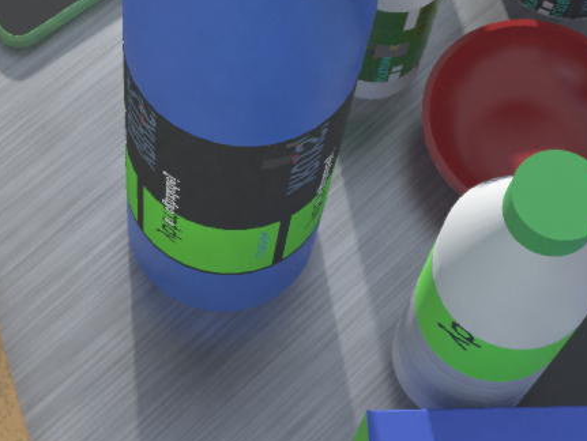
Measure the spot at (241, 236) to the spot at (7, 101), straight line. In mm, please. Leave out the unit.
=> 150
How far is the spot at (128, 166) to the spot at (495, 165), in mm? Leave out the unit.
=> 169
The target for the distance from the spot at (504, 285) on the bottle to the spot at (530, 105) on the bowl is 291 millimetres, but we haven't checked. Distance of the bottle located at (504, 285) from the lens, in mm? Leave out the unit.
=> 495
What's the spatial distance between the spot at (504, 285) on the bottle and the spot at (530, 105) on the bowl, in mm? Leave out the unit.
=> 181
